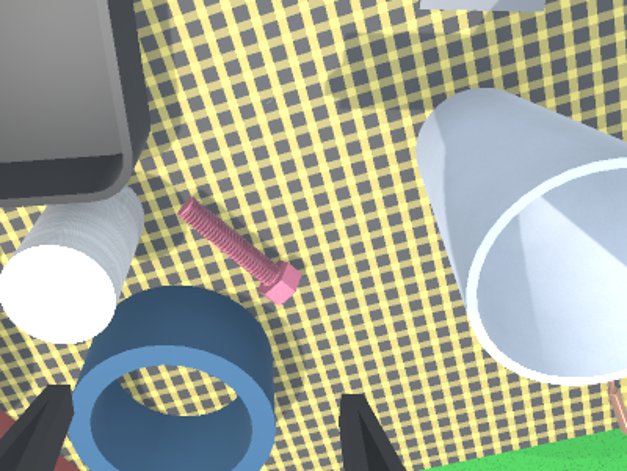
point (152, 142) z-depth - 0.278m
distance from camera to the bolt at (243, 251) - 0.293m
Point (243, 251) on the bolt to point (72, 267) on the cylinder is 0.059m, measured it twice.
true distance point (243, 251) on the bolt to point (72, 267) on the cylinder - 0.059m
